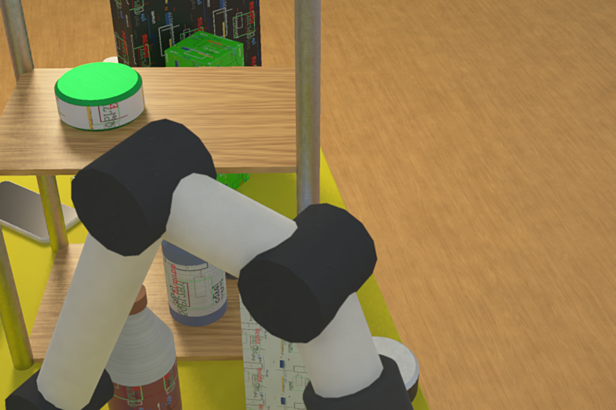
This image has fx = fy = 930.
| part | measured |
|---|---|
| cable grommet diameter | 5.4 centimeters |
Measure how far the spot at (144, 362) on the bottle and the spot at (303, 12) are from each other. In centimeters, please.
around 32.4 centimeters
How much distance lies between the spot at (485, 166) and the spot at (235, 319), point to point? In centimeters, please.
around 159.9 centimeters
